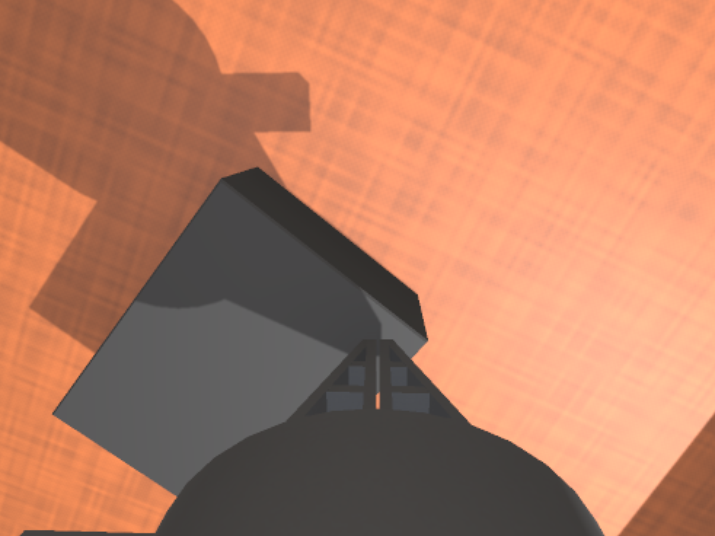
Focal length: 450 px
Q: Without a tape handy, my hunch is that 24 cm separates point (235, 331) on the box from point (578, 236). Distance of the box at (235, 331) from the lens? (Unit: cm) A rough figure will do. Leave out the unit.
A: 16
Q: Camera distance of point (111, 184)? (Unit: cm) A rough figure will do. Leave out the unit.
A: 19
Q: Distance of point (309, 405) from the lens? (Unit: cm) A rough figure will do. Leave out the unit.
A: 11
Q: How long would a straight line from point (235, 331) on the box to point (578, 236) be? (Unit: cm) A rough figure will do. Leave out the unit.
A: 14
